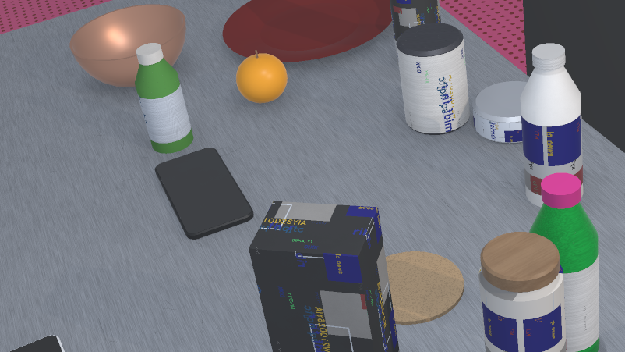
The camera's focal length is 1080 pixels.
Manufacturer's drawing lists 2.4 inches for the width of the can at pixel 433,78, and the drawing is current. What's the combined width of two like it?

That comes to 4.8 inches.

